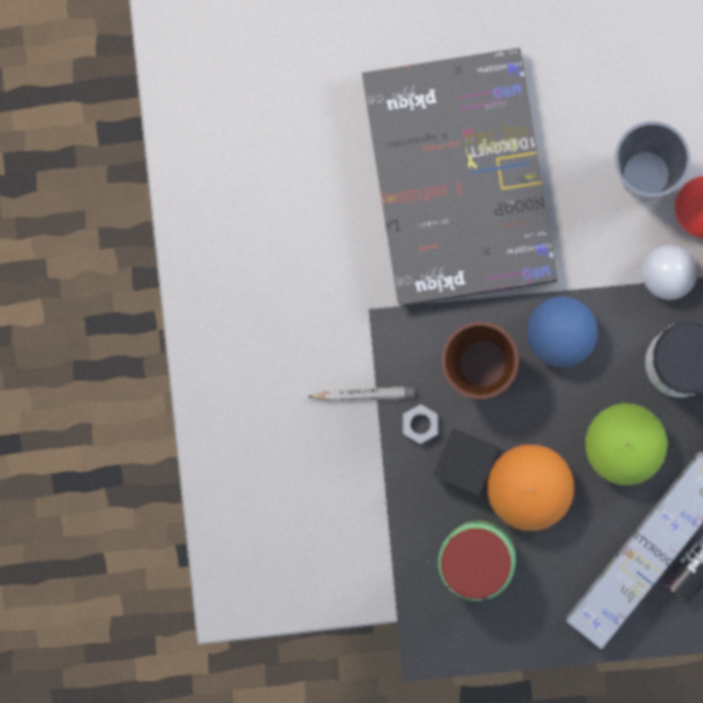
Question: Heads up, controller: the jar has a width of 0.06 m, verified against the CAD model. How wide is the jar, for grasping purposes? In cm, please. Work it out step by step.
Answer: Physical span = 6.0 cm (your figure)
So the width is 6.0 cm.
